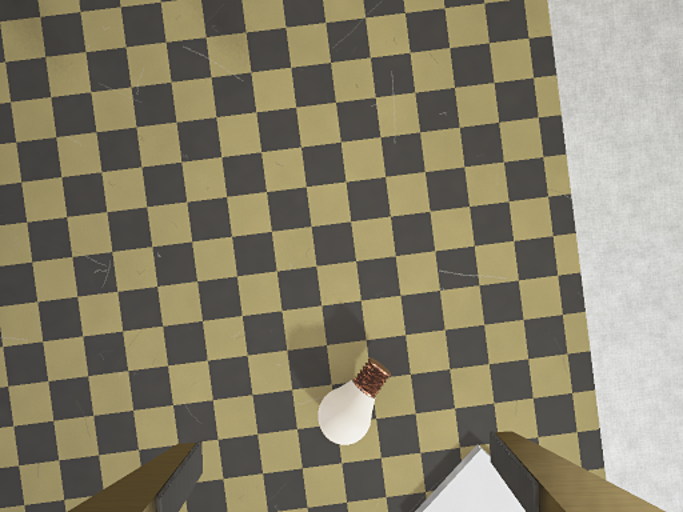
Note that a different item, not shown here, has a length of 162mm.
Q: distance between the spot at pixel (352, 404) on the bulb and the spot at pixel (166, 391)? roughly 100mm
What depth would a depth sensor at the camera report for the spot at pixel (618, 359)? Around 1141mm.
